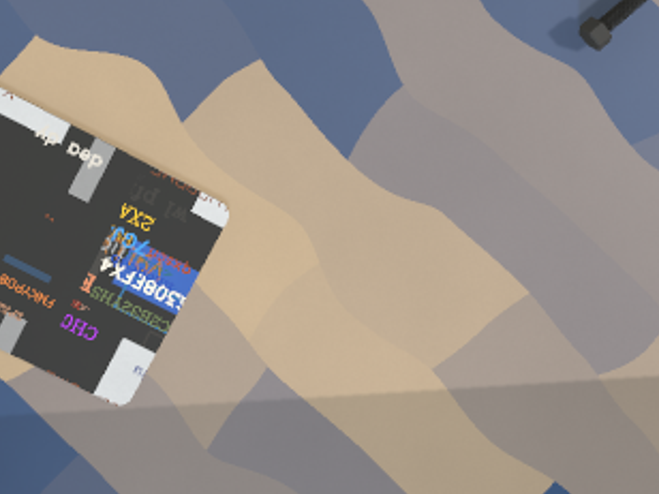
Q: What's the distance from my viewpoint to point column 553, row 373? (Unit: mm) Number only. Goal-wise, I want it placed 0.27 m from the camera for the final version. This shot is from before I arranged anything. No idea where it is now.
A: 241
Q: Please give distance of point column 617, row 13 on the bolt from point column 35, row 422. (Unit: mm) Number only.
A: 160
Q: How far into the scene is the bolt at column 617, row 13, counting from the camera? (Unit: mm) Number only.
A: 220
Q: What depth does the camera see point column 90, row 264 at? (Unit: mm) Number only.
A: 218
